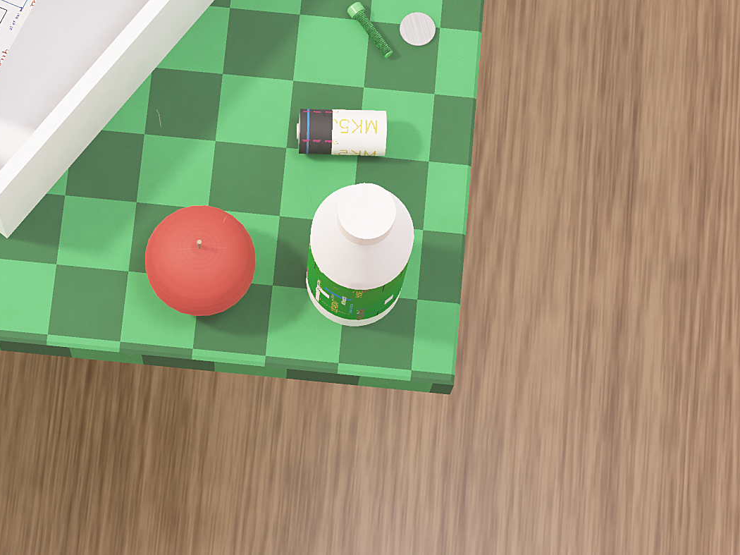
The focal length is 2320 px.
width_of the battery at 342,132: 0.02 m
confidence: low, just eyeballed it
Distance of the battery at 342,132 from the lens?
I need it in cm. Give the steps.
Physical span ≈ 2.5 cm
Edges: (341, 154), (342, 110)
Span in the image = √((342 − 341)² + (154 − 110)²) = 44 px
Depth = focal length × physical span / span in the image = 2320 × 2.5 / 44 = 131.8 cm
